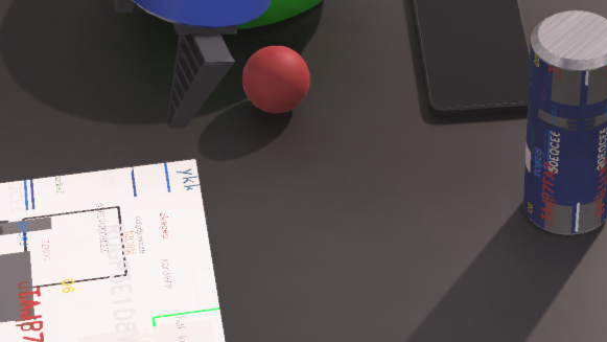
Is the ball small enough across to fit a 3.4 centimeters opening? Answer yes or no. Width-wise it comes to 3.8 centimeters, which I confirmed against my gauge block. No
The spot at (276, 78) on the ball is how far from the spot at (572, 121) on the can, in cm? It comes to 19.5 centimeters.
